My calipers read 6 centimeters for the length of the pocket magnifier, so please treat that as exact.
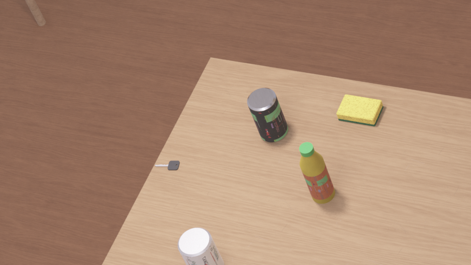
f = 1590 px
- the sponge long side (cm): 9
